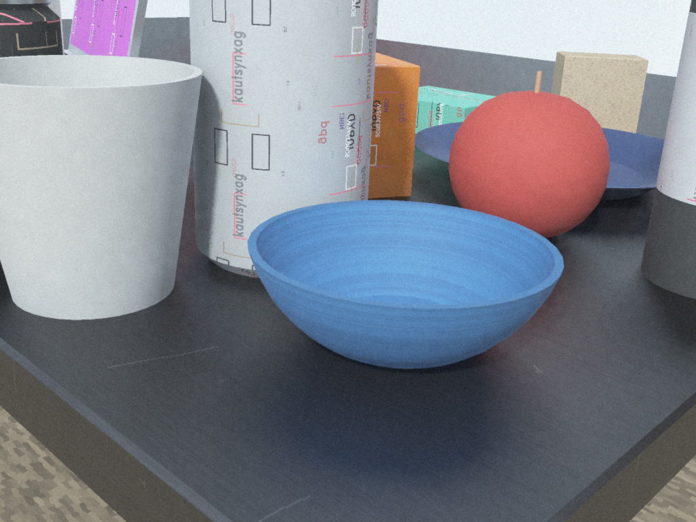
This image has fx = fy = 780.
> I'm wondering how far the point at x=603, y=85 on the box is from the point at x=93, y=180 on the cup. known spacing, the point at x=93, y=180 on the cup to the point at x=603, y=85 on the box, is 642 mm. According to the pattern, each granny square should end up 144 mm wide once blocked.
642 mm.
